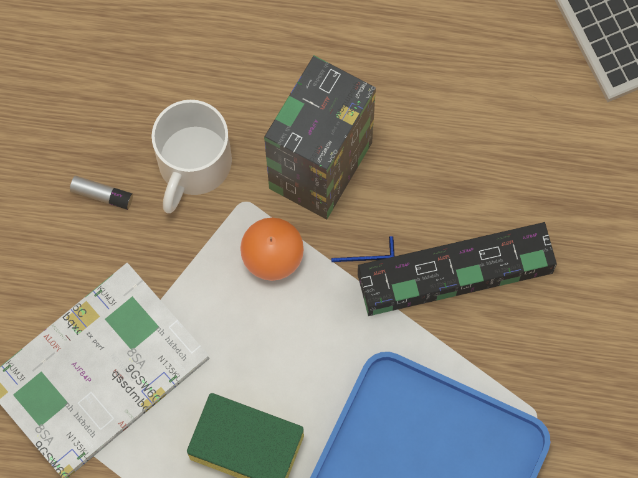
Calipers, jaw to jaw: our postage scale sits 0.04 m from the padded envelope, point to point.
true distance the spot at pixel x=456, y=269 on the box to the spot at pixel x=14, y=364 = 0.47 m
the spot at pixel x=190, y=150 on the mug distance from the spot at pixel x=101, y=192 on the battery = 0.11 m
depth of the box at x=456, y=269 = 1.93 m
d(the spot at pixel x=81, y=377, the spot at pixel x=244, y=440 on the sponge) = 0.19 m
